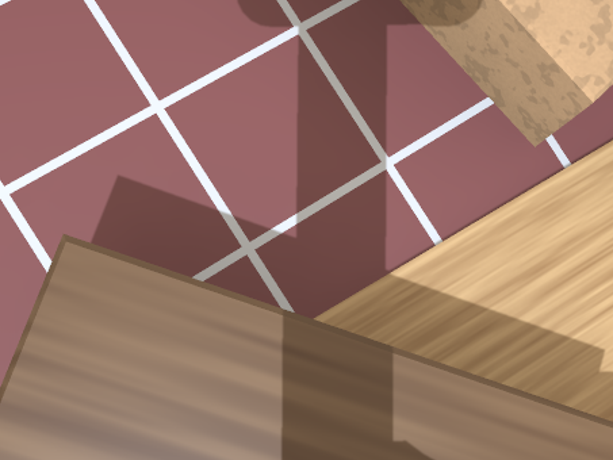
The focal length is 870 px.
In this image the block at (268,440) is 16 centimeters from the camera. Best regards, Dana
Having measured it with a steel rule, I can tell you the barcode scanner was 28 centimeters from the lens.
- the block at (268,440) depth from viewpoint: 16 centimeters.
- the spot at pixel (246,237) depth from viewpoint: 21.2 centimeters.
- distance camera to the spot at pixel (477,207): 21.8 centimeters.
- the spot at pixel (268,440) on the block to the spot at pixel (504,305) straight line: 7.9 centimeters.
